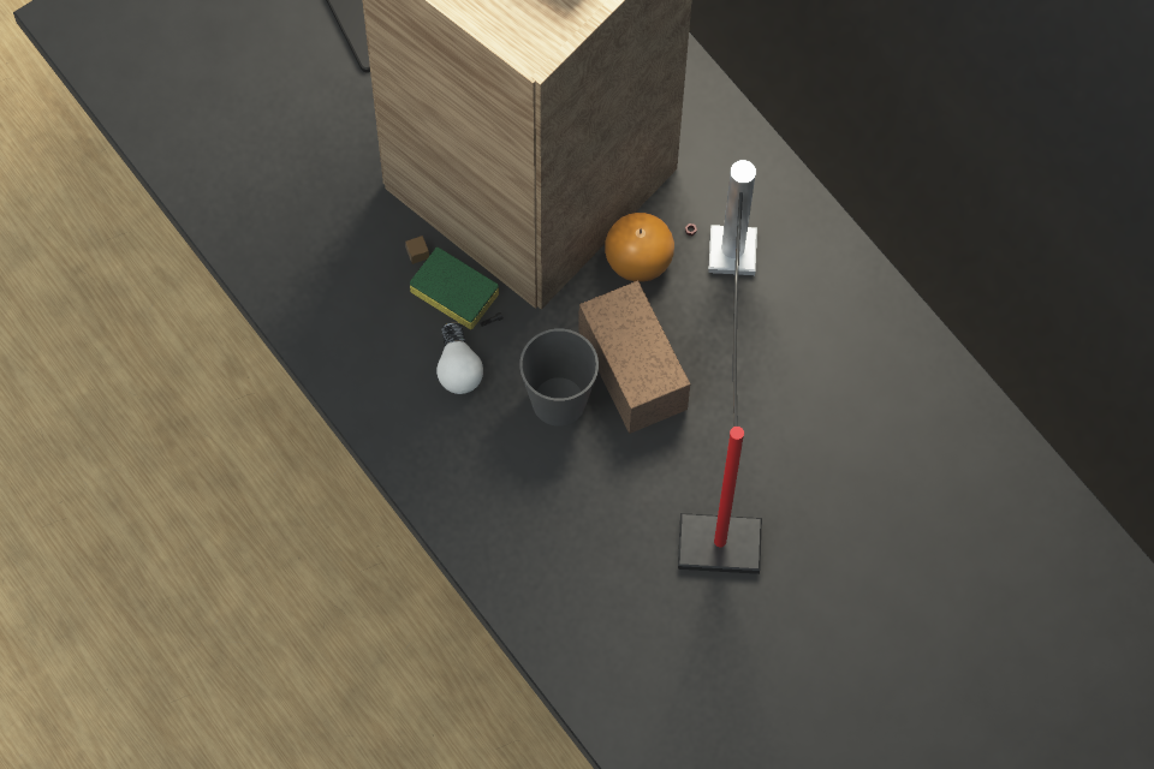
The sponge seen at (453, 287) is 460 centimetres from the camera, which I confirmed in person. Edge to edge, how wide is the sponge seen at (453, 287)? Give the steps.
Distance = 460.0 cm (as stated)
Endpoints: (440, 310), (468, 265)
Size in the image = sqrt((468 - 440)**2 + (310 - 265)**2) = 53 px
Focal length ~ 2960 px
Actual size = distance * size in the image / focal length = 460.0 * 53 / 2960 = 8.2 cm
